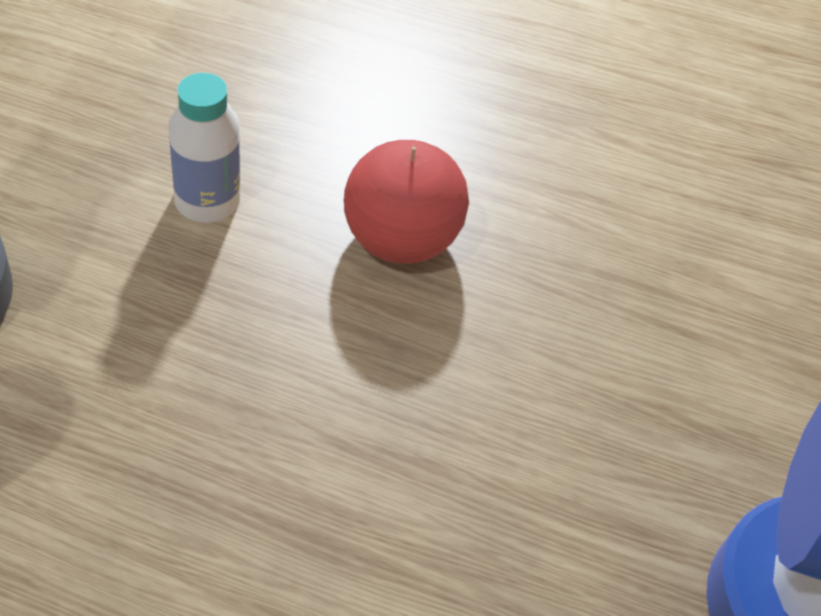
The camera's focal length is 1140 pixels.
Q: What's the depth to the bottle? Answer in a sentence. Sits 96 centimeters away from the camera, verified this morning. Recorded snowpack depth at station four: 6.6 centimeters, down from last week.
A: Seen from the camera, the bottle lies at a depth of 96 centimeters.
